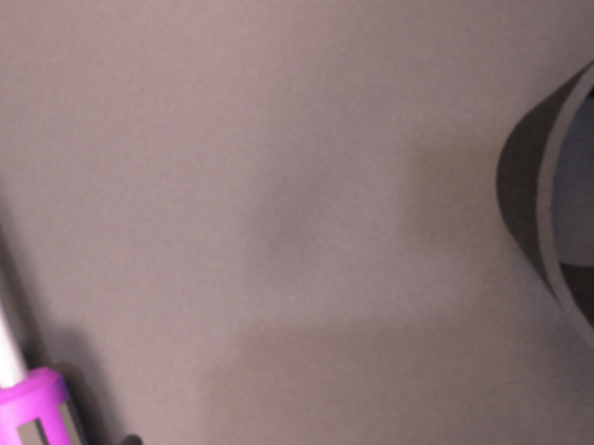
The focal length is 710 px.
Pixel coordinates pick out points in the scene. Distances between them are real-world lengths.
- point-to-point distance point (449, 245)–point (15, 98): 14.4 cm
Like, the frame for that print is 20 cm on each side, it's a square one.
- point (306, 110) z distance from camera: 22.7 cm
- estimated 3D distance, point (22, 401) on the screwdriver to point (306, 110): 11.9 cm
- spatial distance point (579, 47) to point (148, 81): 13.9 cm
